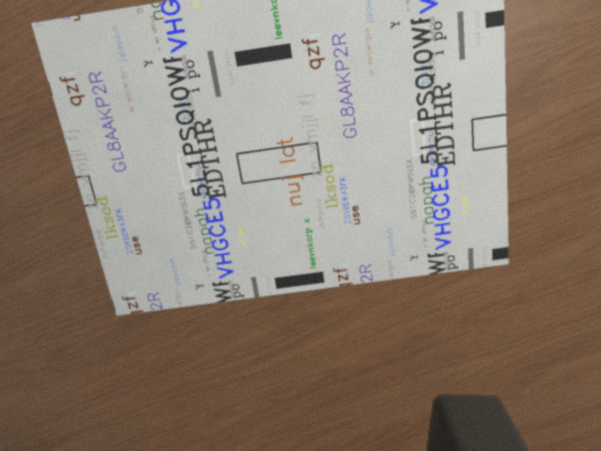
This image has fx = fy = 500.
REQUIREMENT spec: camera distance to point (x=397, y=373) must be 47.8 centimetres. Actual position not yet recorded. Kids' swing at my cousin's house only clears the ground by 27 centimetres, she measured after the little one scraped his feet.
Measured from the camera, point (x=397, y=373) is 39.9 centimetres away.
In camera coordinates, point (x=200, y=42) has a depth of 32.2 centimetres.
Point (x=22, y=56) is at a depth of 32.5 centimetres.
